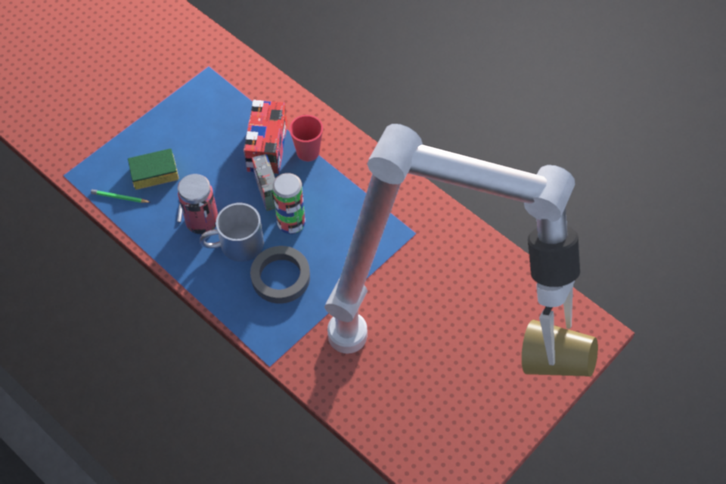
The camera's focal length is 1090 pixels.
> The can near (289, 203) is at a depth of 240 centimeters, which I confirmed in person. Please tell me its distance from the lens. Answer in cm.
240 centimeters
